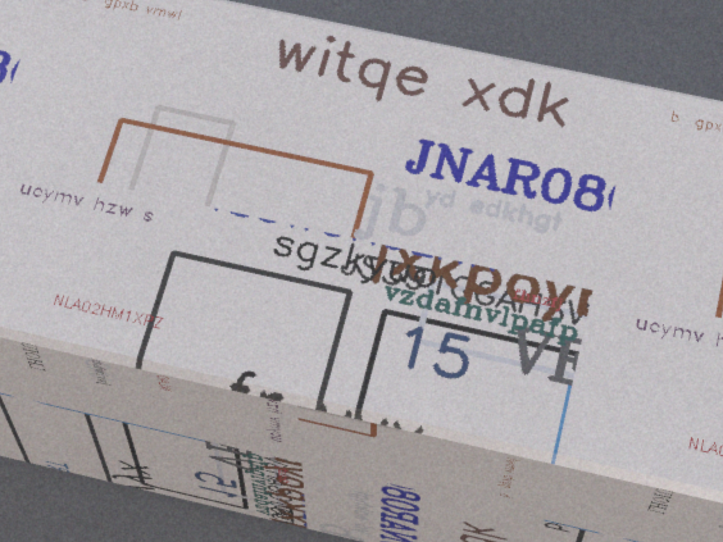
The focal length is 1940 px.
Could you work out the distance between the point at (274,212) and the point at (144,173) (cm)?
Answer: 1.4 cm.
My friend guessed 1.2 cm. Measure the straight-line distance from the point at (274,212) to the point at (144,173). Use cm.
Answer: 1.4 cm.
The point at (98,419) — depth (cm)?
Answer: 20.3 cm.
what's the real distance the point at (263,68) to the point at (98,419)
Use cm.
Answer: 4.1 cm.
